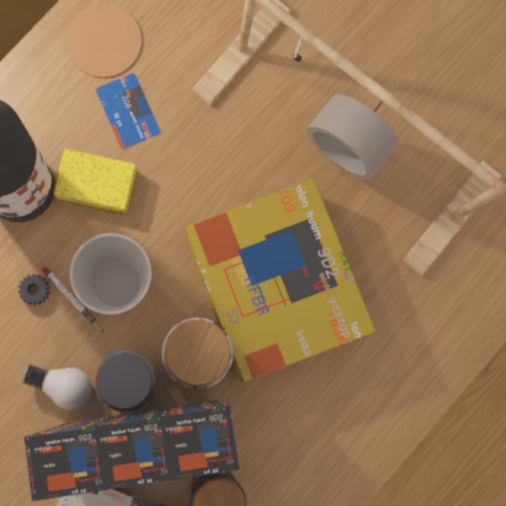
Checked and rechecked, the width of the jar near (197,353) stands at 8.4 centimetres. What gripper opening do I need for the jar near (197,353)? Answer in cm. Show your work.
Real size ~ 8.4 cm, as given
There's nothing to calculate: the width is 8.4 cm.
